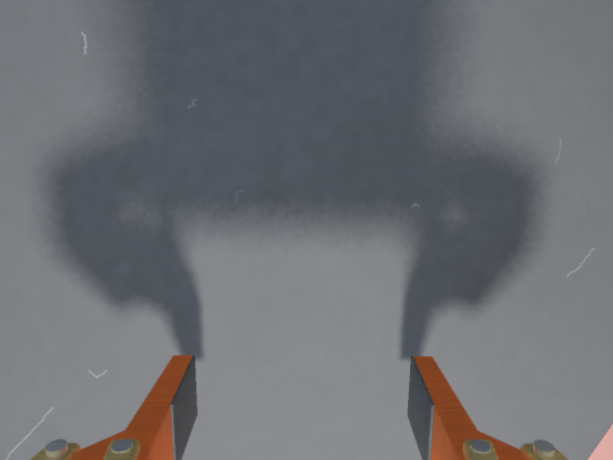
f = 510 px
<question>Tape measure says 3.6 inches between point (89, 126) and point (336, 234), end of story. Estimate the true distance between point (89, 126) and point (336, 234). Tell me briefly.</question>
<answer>3.6 inches</answer>
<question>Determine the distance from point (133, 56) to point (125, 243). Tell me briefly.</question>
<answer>I get 2.5 inches.</answer>
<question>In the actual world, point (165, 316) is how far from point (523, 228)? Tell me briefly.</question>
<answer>I get 5.3 inches.</answer>
